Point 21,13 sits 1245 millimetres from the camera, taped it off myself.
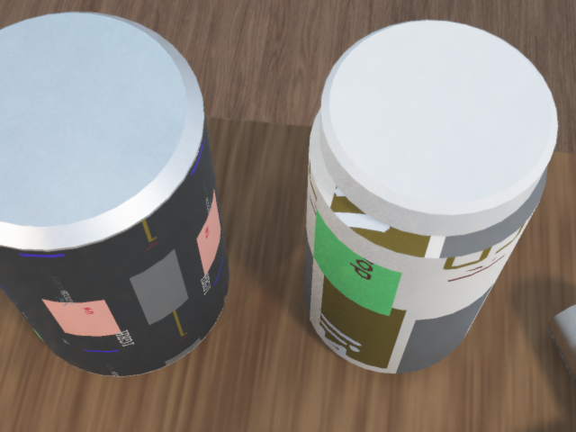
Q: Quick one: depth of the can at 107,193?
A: The depth is 202 millimetres.
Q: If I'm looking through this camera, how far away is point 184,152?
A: The camera is 210 millimetres from point 184,152.
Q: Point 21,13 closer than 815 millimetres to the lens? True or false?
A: false
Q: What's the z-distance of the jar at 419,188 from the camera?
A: 191 millimetres.
